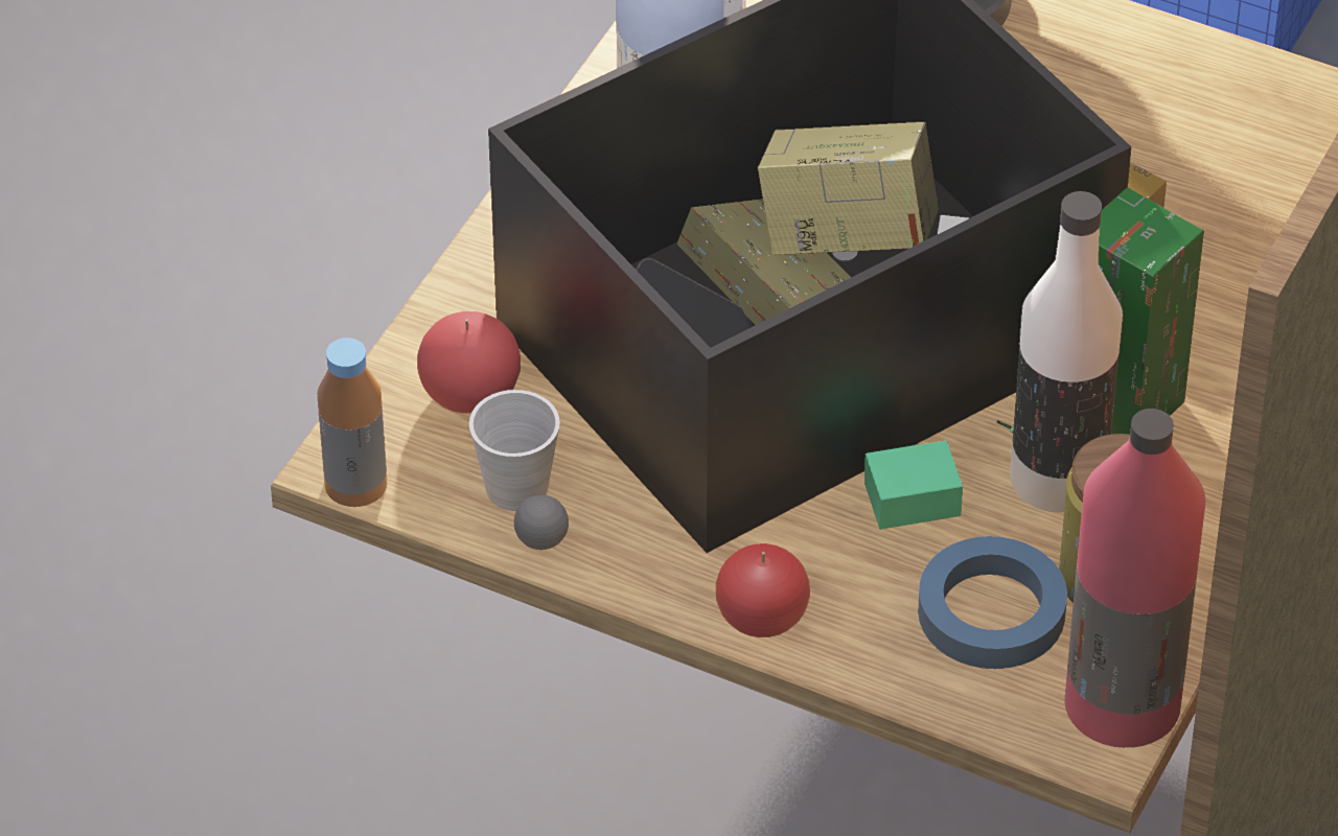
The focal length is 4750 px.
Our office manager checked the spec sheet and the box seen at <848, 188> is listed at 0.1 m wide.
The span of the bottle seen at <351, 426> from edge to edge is 0.04 m.
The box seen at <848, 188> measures 0.1 m across.
